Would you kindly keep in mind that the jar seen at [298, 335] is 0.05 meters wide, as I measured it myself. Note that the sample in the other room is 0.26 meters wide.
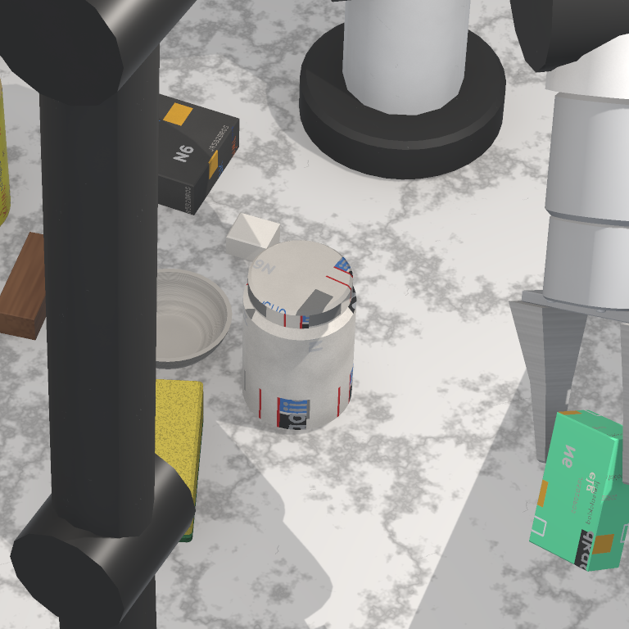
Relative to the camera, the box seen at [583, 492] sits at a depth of 1.08 meters.
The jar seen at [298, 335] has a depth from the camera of 1.24 meters.
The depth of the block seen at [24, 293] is 1.33 meters.
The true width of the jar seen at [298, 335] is 0.05 meters.
